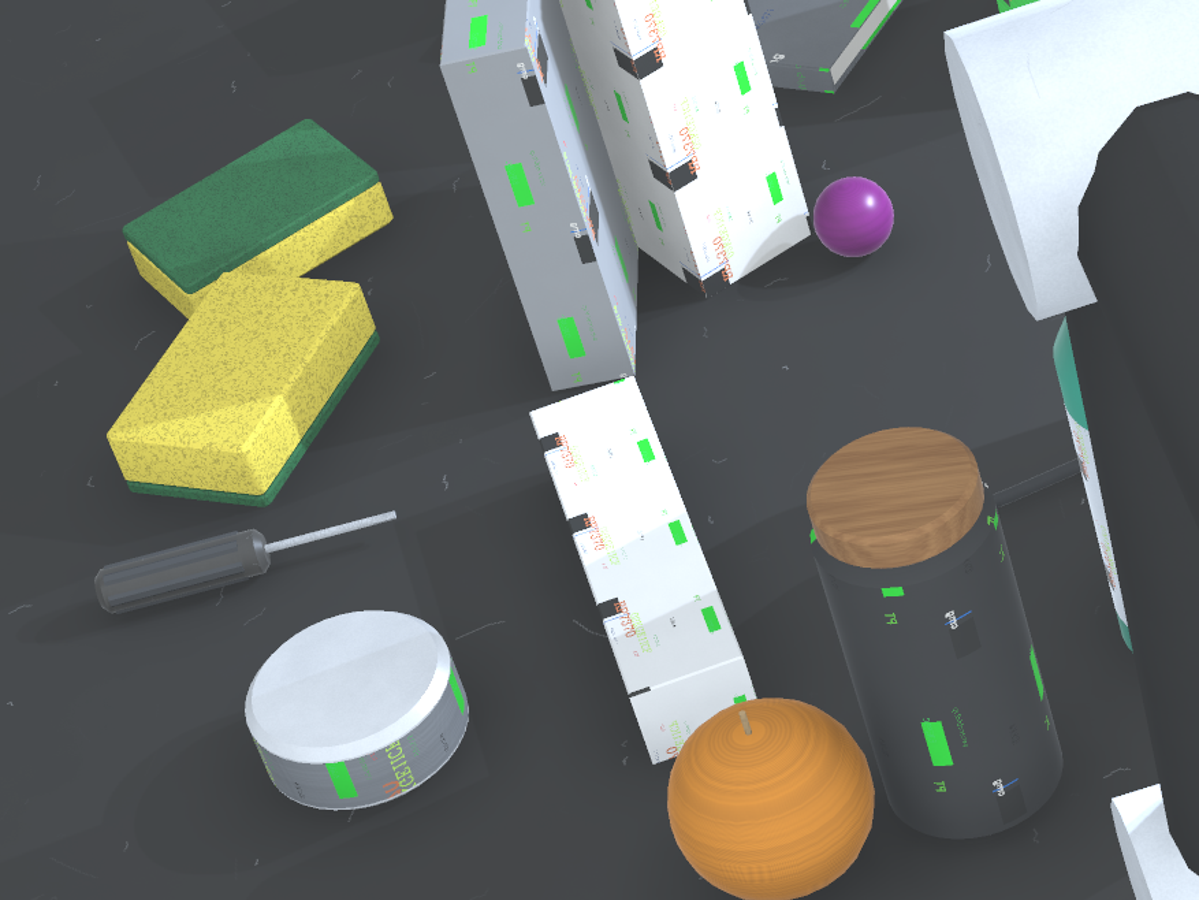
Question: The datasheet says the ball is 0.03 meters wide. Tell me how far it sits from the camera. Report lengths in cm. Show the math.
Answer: Actual size ~ 3.0 cm (your figure)
Opposite edges: (814, 216), (893, 216)
Size in the image = 893 - 814 = 79 px
Focal length ~ 4280 px
Distance = focal length * actual size / size in the image = 4280 * 3.0 / 79 = 162.5 cm
